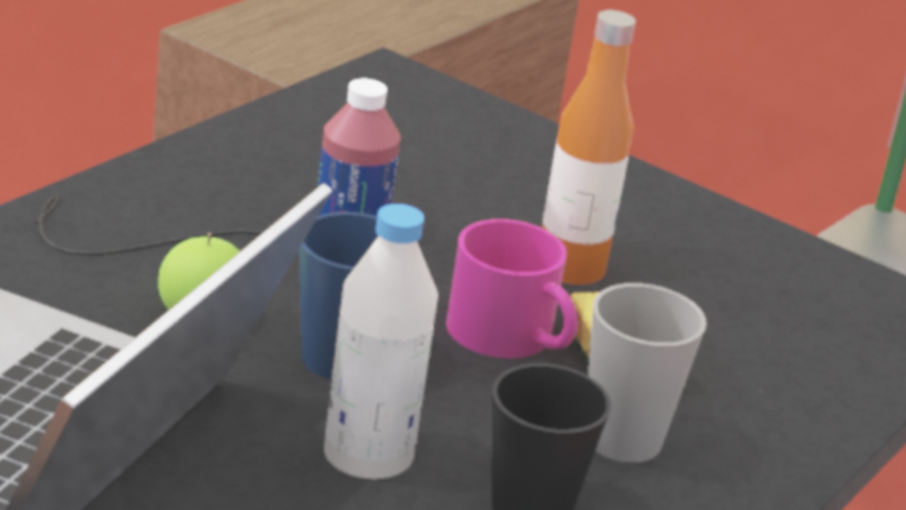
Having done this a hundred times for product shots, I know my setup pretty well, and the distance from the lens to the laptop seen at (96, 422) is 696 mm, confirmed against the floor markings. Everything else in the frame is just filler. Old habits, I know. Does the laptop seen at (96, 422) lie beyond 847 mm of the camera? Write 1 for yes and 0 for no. 0
